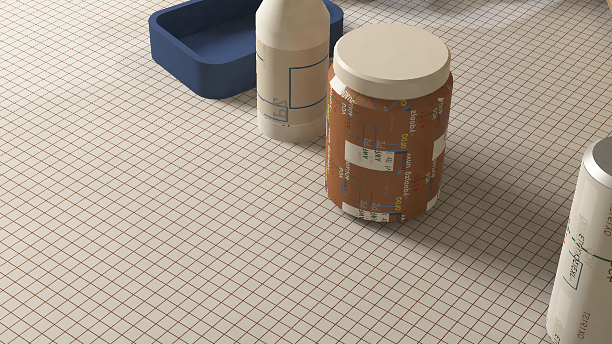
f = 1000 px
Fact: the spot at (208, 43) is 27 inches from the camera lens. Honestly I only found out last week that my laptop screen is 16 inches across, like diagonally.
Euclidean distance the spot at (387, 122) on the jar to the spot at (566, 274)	5 inches.
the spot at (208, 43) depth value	27 inches.
